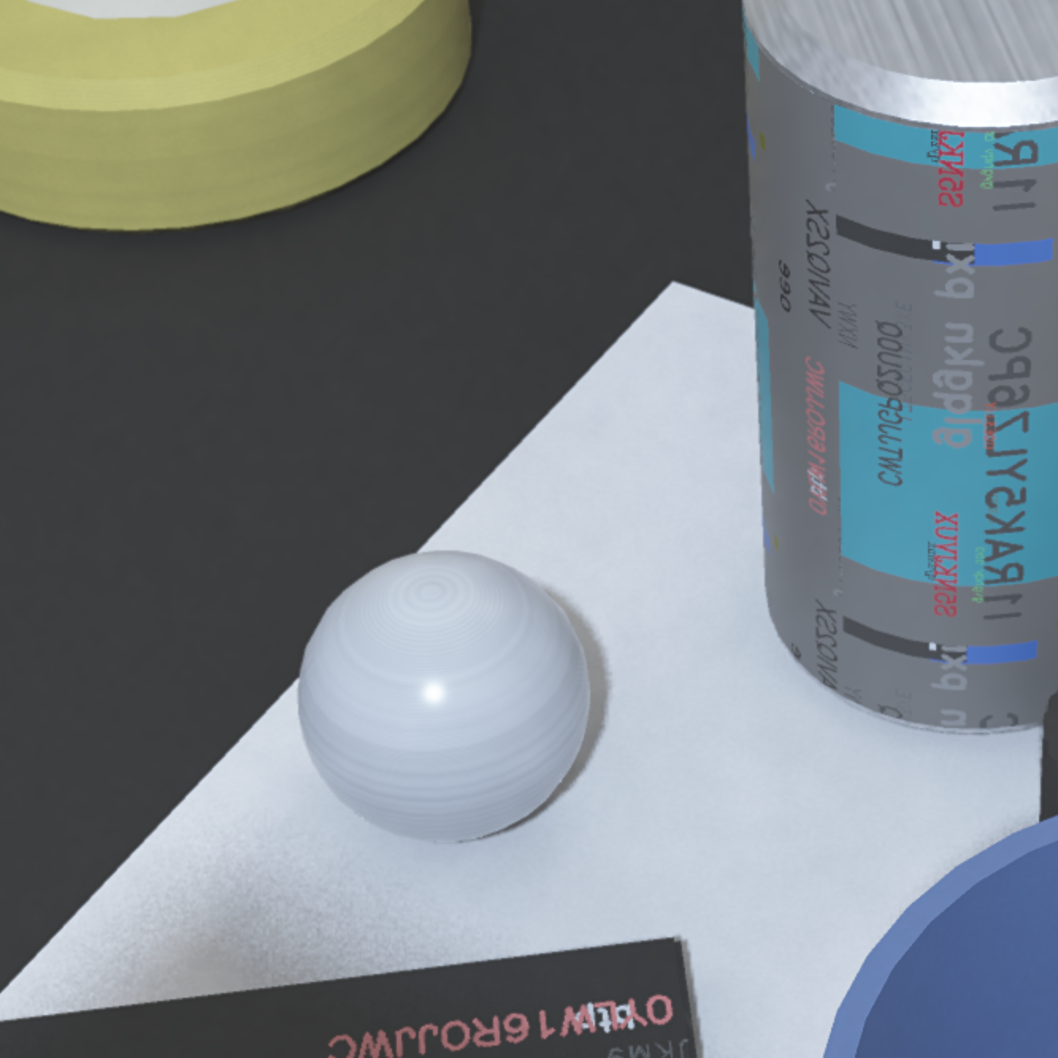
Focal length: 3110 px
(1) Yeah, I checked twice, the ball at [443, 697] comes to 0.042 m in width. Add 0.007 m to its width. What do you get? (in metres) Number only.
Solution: 0.049
